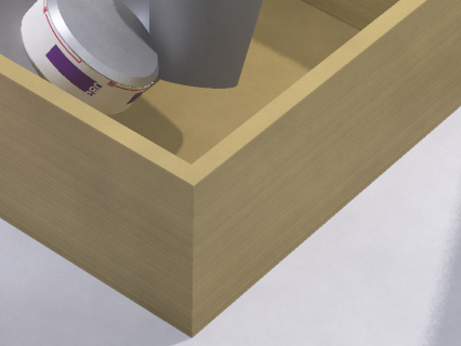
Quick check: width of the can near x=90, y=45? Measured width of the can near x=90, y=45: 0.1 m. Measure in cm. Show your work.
True size = 10.0 cm, as given
So the width is 10.0 cm.
